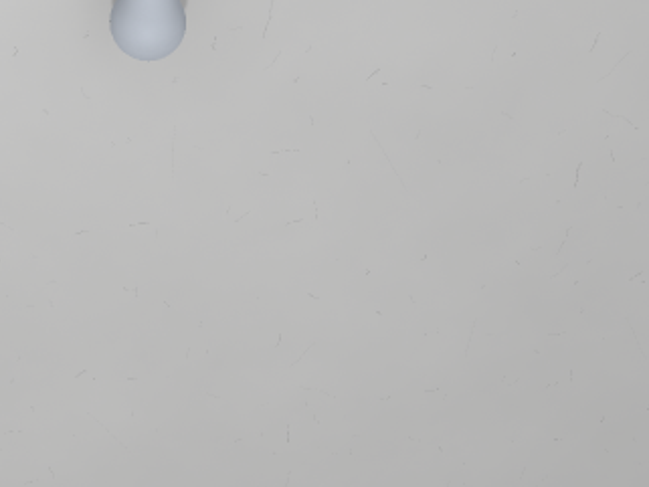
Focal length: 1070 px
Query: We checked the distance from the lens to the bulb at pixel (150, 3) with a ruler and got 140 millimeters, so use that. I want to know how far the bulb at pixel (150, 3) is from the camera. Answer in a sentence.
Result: The answer is 140 millimeters.
